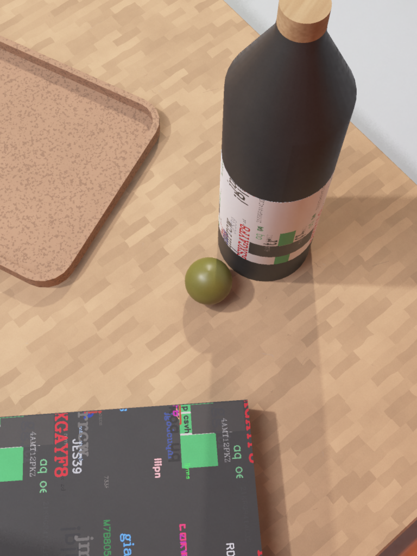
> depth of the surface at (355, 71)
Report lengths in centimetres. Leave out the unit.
168.9
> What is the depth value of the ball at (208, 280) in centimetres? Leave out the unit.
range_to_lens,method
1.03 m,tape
103
